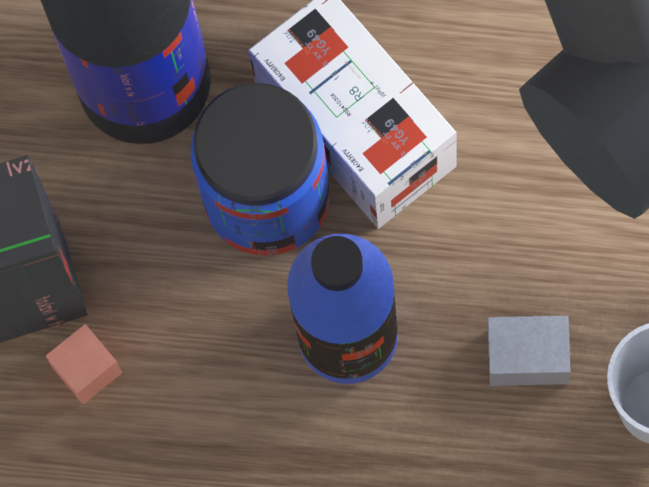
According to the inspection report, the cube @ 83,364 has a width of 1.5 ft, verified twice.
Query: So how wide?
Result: About 0.1 ft, going by the photo. Is 1.5 ft a typo?
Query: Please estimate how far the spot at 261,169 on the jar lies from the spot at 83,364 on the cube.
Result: roughly 0.6 ft
